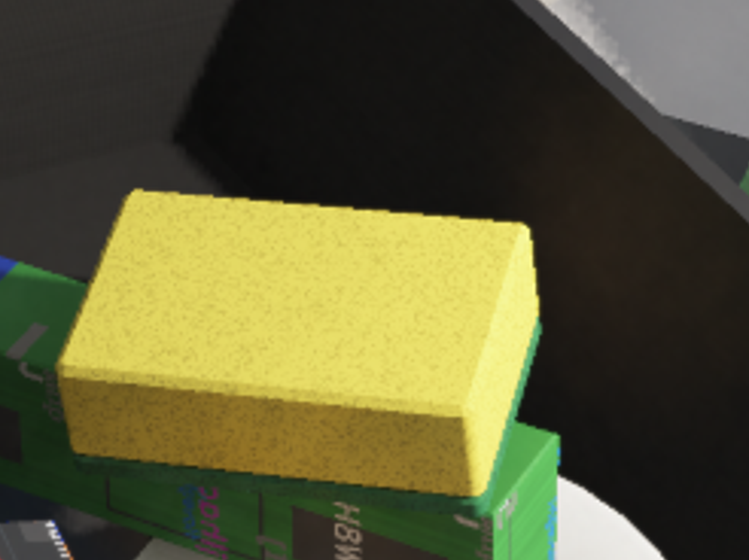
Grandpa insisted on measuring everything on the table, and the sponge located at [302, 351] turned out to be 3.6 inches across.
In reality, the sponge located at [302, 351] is 3.6 inches wide.
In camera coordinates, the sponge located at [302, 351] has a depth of 49.3 inches.
